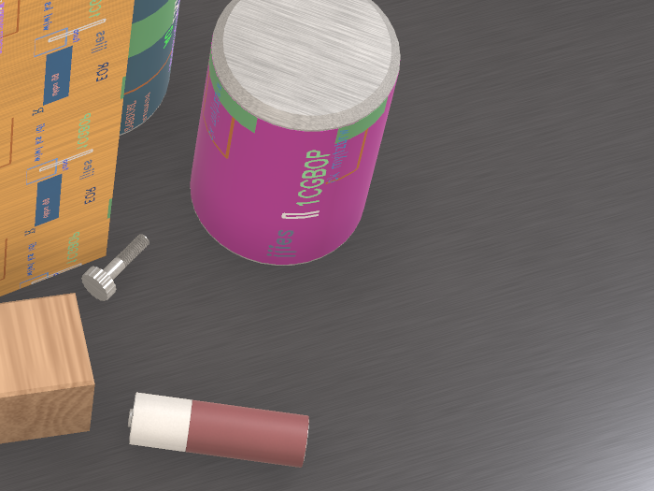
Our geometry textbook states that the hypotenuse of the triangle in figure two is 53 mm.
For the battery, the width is 20 mm.
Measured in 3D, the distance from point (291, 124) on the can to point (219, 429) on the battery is 125 mm.
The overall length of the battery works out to 71 mm.
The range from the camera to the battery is 1153 mm.
